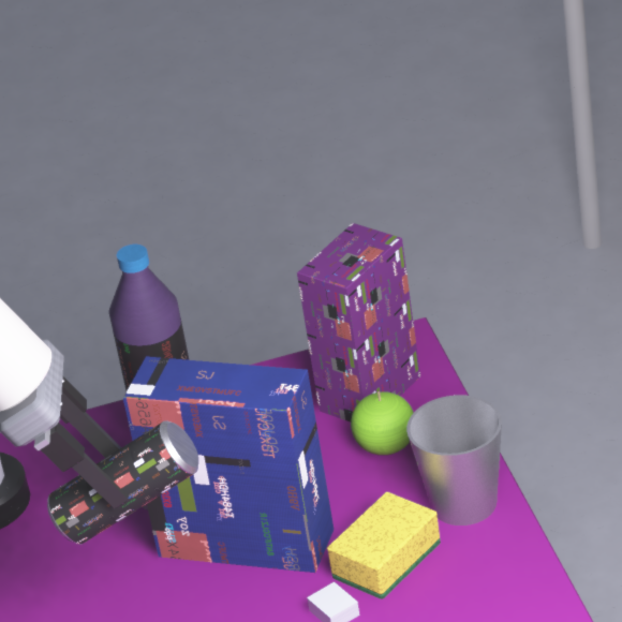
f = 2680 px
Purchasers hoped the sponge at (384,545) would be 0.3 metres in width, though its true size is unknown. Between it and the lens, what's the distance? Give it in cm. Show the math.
Physical size ≈ 7.0 cm
Edge pixels: (358, 518), (410, 571)
Apparent size = sqrt((410 - 358)^2 + (571 - 518)^2) = 74 px
Distance from the camera = focal length * physical size / apparent size = 2680 * 7.0 / 74 = 253.5 cm
